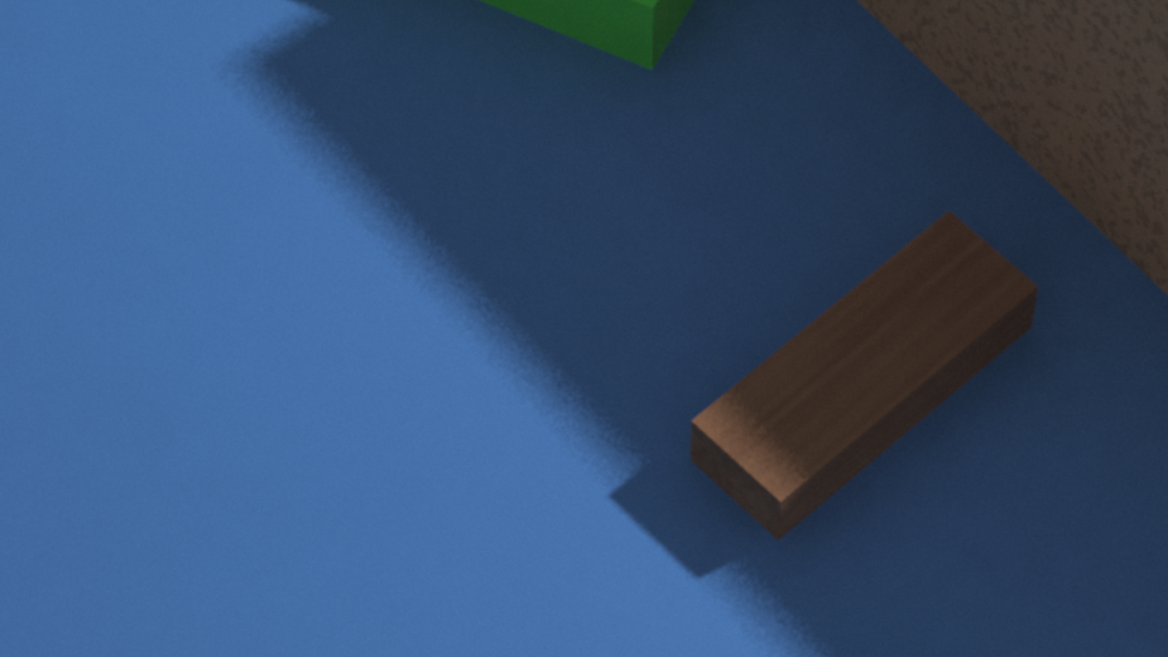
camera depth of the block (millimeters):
956
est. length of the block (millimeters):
91
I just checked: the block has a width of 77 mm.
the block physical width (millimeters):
77
